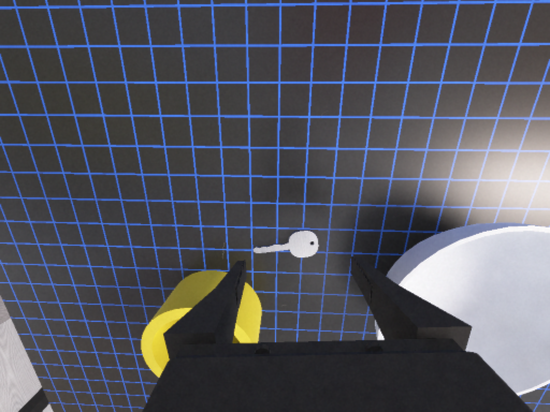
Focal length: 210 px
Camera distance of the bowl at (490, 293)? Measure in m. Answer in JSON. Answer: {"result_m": 0.189}
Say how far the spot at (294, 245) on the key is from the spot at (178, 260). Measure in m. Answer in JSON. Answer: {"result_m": 0.112}
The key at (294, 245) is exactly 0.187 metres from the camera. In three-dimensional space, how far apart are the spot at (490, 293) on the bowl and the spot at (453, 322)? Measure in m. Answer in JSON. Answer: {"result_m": 0.186}
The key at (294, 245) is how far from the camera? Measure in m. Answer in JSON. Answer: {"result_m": 0.187}
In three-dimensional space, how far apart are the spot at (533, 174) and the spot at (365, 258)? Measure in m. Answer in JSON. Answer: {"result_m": 0.143}
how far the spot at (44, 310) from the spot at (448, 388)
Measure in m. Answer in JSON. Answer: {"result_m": 0.347}
